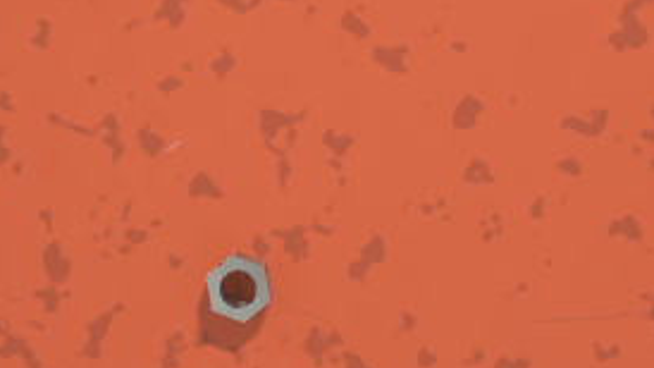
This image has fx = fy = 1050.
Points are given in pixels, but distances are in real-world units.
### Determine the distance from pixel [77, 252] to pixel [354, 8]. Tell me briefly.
Somewhere around 8 cm.

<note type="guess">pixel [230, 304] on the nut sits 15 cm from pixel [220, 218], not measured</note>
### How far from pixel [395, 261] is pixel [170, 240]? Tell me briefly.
Around 5 cm, point to point.

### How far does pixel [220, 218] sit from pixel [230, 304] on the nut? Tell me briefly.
Approximately 2 cm.

